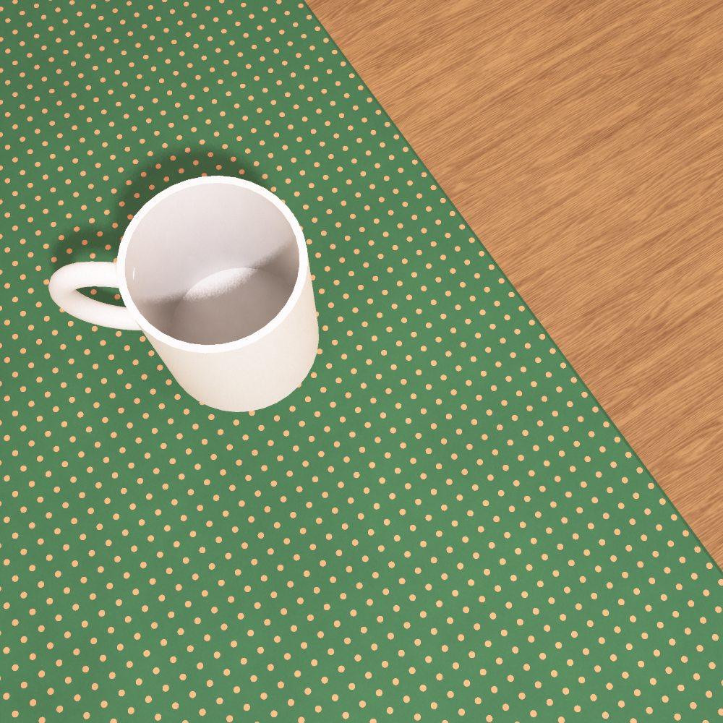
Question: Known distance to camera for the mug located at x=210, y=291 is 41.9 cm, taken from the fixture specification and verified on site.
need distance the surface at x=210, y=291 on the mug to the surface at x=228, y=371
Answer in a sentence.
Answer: It comes to 7.9 cm.

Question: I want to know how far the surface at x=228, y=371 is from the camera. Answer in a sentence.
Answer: That's 35 cm.

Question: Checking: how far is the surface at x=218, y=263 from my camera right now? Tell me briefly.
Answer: 41.4 cm from the camera.

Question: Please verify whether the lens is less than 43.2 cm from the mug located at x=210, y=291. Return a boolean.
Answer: True

